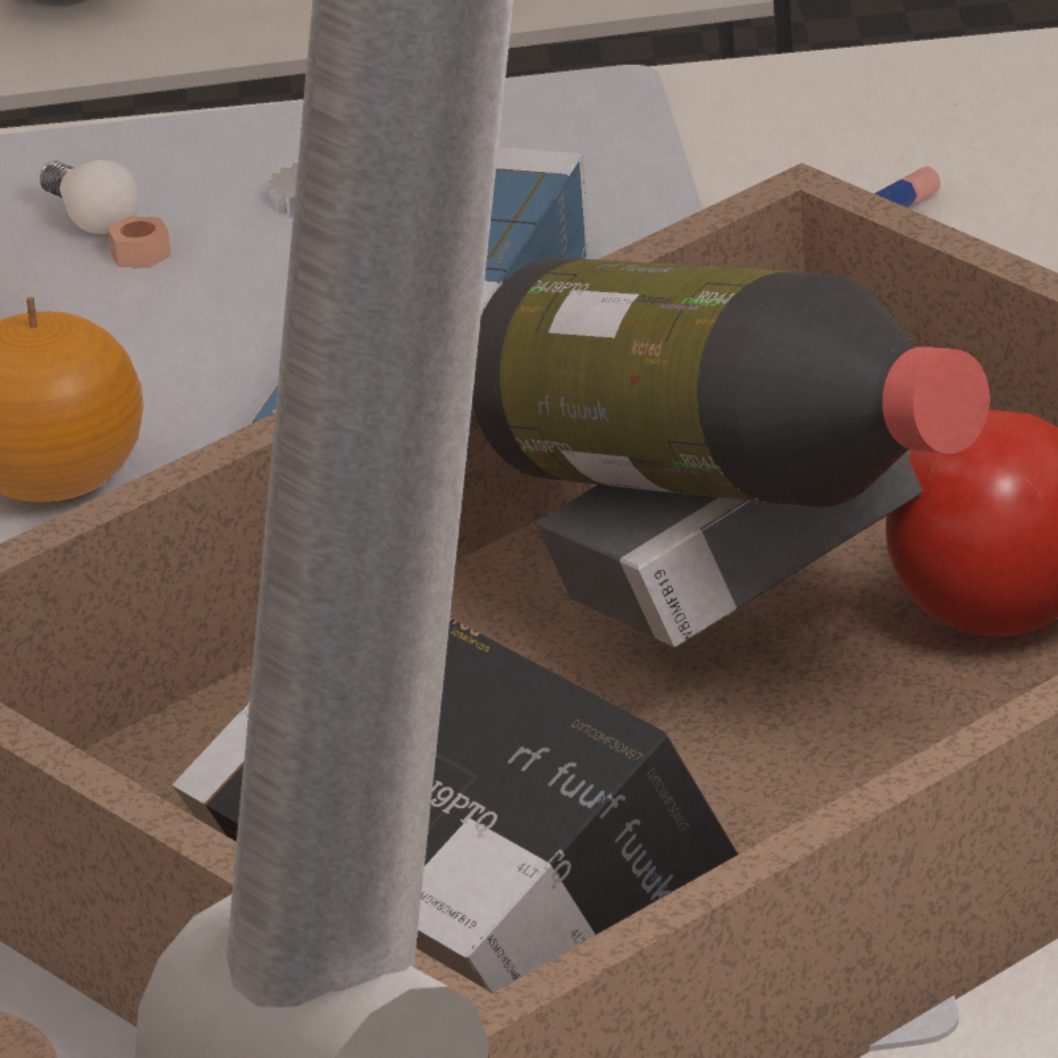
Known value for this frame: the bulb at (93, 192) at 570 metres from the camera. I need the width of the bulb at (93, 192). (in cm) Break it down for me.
570 metres can't be right, so I'll go by the picture.
Distance ≈ 207.9 cm
Edge pixels: (58, 197), (138, 197)
Size in pixels = 138 - 58 = 80 px
Focal length ≈ 5900 px
Physical size = distance · size in pixels / focal length = 207.9 · 80 / 5900 = 2.8 cm
